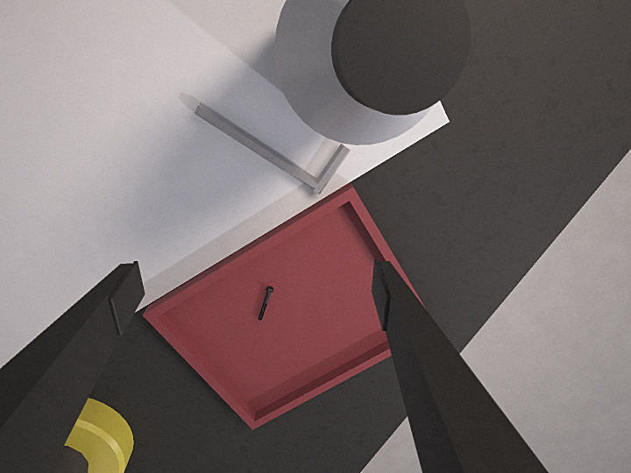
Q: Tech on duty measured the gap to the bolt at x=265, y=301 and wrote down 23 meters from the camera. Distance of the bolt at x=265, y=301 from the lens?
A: That 23 meters doesn't fit this picture. I'd estimate 0.276 meters.
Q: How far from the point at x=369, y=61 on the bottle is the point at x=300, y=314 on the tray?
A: Just about 0.219 meters.
